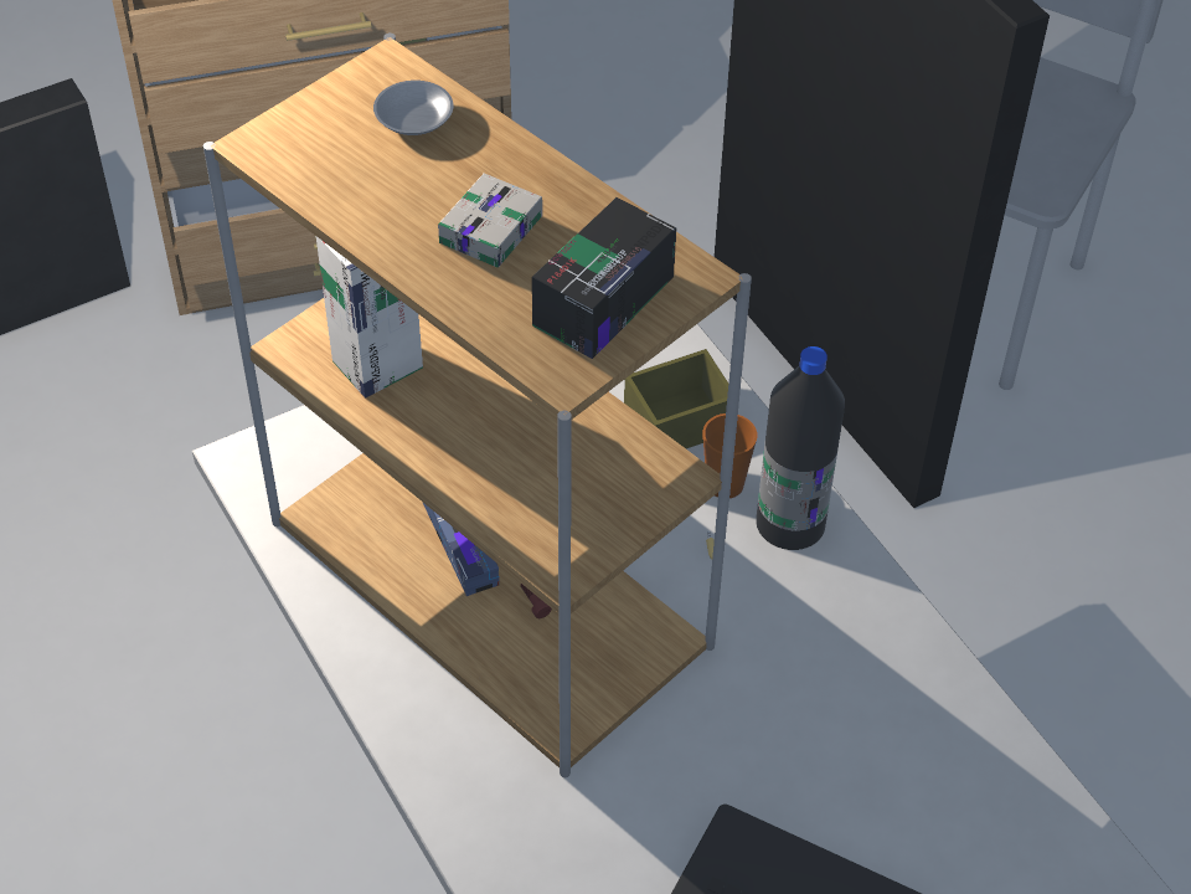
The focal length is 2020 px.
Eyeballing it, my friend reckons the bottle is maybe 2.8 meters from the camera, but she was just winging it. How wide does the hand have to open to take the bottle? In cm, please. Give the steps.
Distance ≈ 240.1 cm
Endpoints: (765, 442), (836, 453)
Span in pixels = √((836 - 765)² + (453 - 442)²) = 72 px
True span = distance · span in pixels / focal length = 240.1 · 72 / 2020 = 8.6 cm
